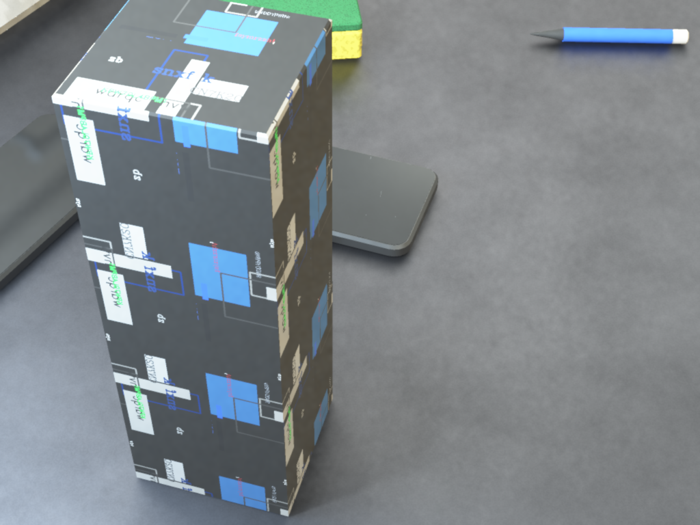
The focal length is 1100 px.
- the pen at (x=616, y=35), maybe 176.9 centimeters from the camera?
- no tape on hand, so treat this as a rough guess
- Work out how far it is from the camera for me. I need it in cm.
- 71.9 centimeters
